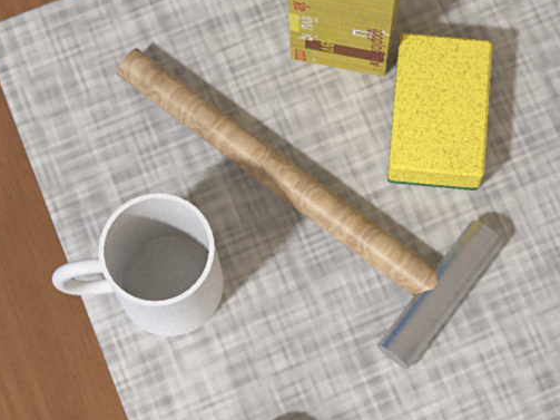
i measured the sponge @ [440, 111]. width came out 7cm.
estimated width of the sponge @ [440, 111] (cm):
7
